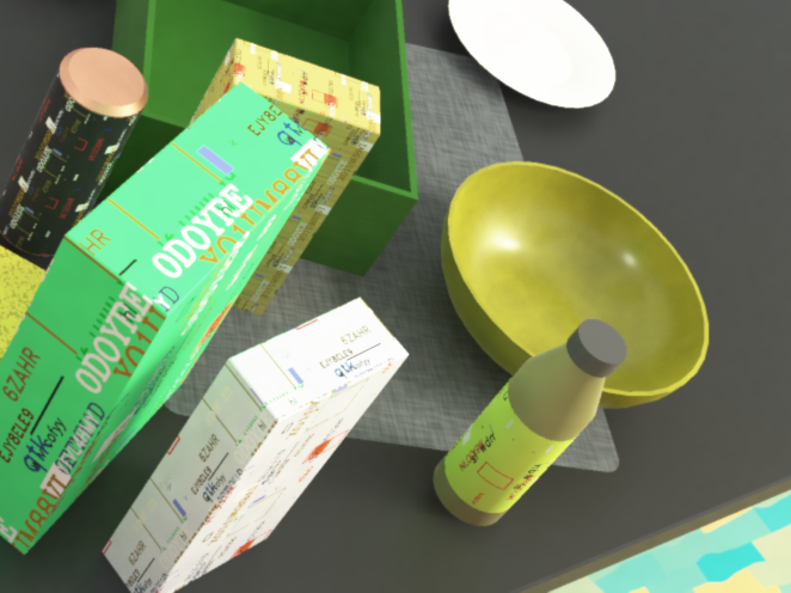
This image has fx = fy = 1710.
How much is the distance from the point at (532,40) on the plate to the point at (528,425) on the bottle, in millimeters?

498mm.

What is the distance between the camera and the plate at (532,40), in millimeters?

1387mm.

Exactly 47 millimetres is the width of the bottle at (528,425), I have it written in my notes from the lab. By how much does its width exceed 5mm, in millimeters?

42mm.

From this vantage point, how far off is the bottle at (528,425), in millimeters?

956mm.

